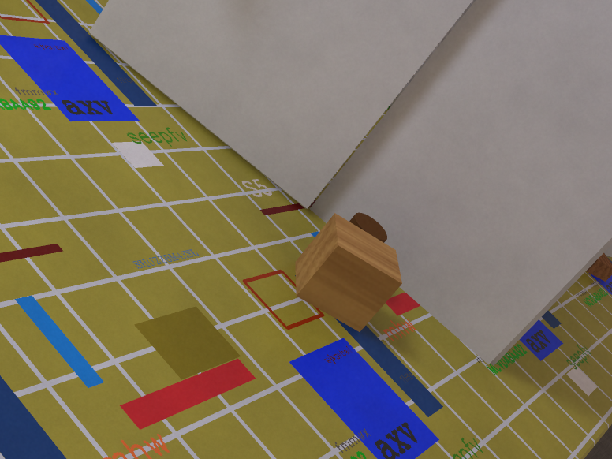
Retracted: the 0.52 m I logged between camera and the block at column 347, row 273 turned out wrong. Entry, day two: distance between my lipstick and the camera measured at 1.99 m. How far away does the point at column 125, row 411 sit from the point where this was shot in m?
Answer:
0.42 m
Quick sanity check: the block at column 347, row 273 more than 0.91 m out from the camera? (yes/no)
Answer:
No
